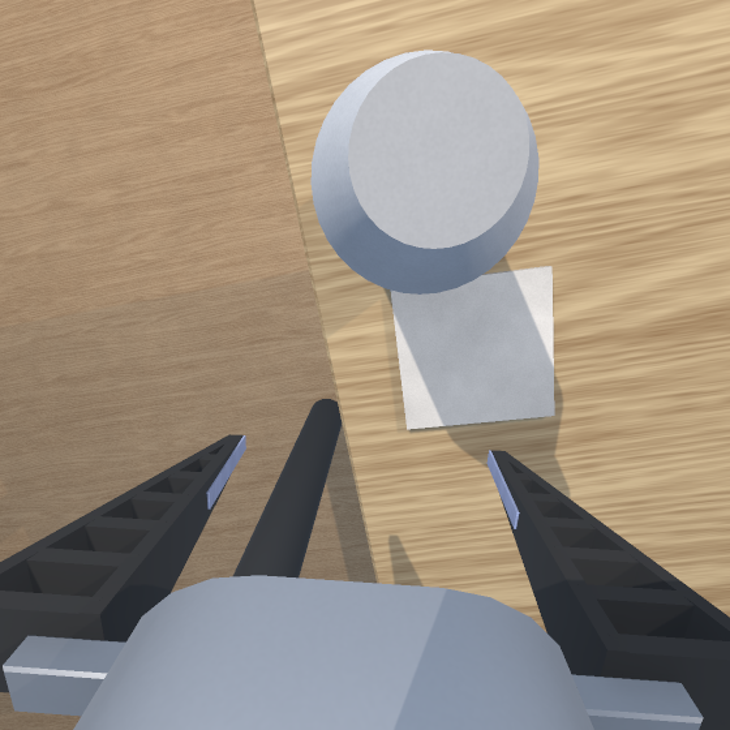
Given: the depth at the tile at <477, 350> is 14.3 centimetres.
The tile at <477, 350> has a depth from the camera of 14.3 centimetres.
